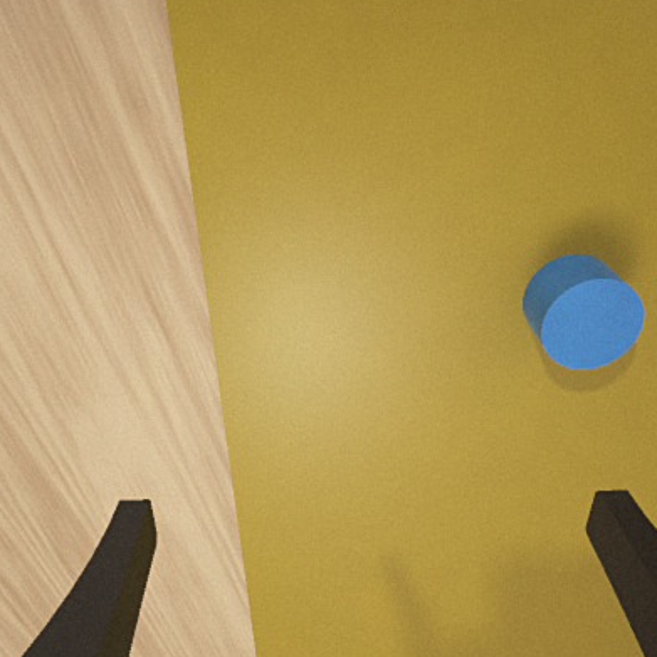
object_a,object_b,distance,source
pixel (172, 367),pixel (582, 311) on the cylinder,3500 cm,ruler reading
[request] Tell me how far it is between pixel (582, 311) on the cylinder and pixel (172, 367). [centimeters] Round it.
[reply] 3500 cm can't be right. It looks like about 16 cm.
